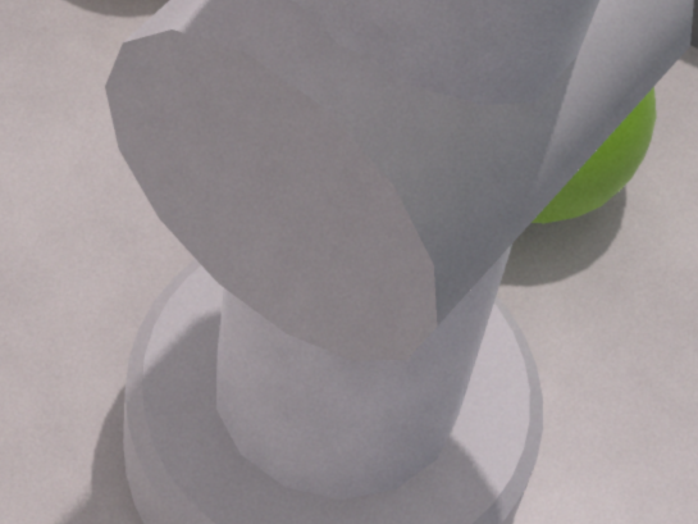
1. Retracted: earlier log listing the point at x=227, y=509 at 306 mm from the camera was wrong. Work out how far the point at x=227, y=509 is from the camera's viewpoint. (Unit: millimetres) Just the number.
519
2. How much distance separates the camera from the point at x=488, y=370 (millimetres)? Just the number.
547
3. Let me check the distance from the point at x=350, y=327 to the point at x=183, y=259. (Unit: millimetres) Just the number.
182
